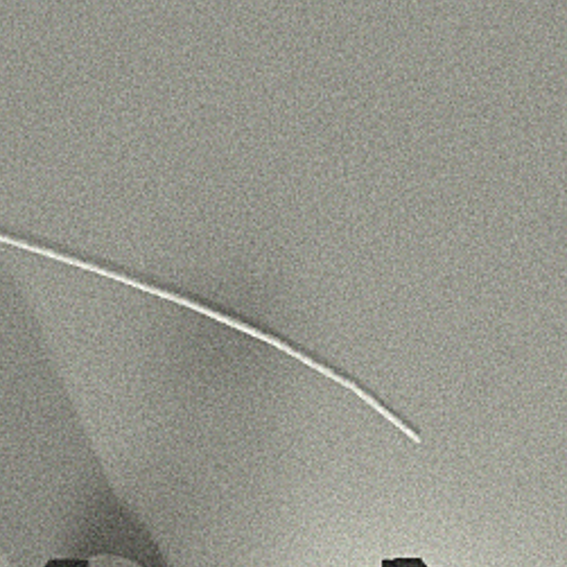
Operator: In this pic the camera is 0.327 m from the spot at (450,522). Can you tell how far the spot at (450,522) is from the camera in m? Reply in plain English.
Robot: You said it's 0.327 m.
